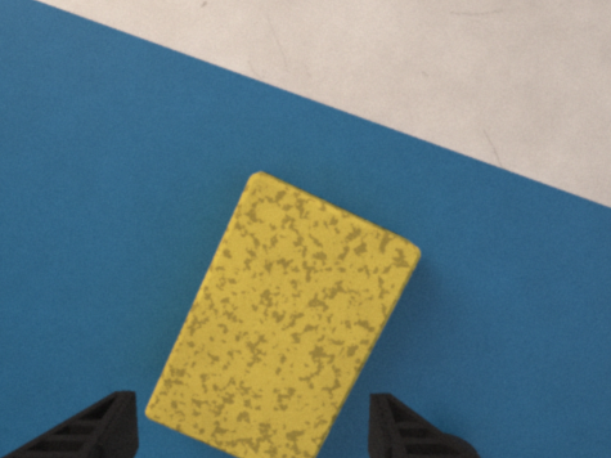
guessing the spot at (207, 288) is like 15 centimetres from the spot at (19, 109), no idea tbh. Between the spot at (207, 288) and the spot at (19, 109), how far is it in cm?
11.4cm
